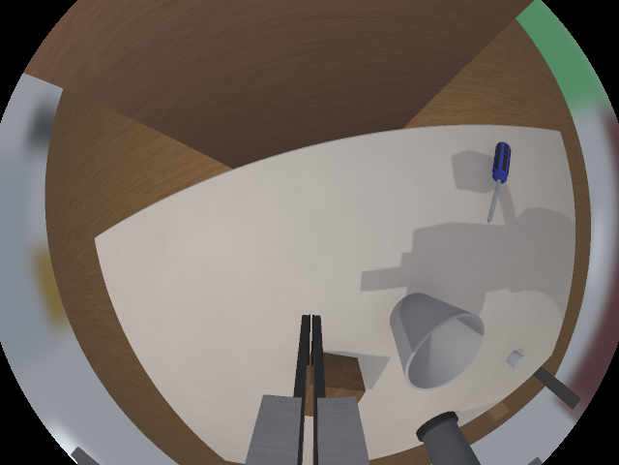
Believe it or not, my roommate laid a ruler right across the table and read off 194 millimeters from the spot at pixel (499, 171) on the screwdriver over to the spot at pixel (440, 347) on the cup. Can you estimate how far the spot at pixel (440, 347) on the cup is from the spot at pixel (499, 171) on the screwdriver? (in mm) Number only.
194

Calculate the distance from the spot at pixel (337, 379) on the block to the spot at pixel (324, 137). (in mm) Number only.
895

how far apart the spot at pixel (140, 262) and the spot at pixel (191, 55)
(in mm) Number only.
347

